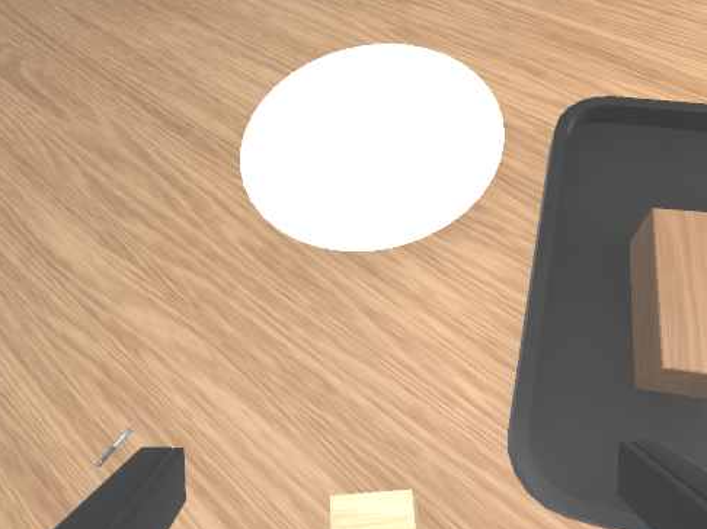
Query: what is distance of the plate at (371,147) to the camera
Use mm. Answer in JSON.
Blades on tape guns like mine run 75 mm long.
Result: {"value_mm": 340}
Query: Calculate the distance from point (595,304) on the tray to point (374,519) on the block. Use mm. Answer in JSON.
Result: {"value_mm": 159}
